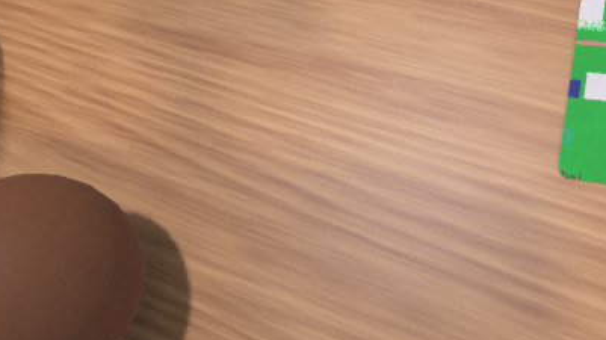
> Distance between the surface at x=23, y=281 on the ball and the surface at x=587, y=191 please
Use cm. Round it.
14
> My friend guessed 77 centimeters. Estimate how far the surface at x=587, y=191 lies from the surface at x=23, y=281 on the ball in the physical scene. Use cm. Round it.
14
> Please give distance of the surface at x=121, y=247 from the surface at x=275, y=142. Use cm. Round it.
5
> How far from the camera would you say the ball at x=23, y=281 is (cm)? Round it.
15
